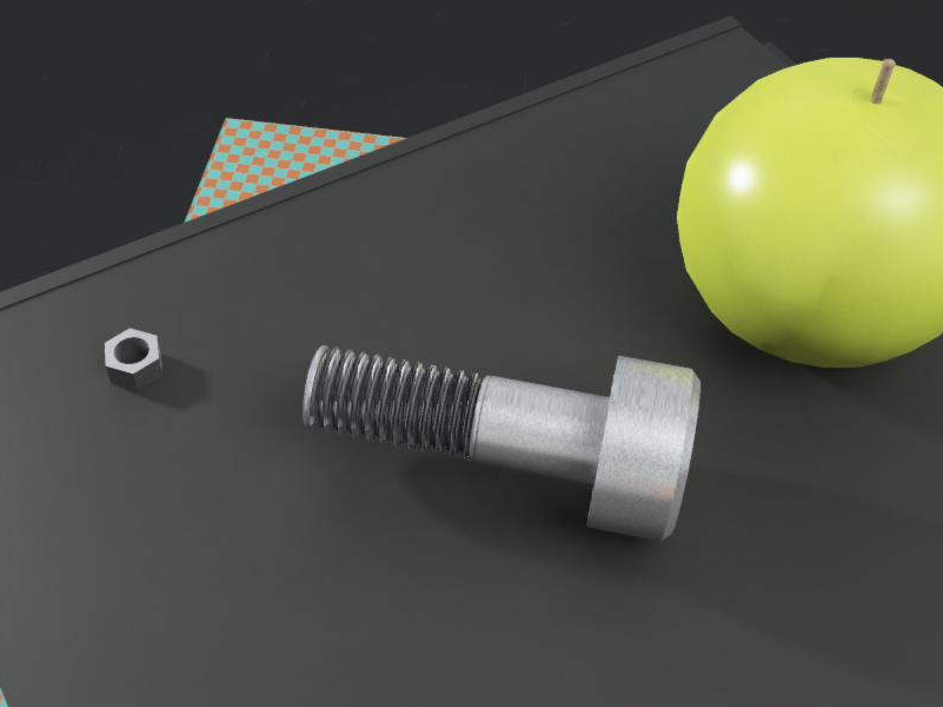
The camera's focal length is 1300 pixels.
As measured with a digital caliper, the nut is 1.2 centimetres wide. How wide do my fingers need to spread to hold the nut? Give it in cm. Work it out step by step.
Real size = 1.2 cm (given)
There's nothing to calculate: the width is 1.2 cm.
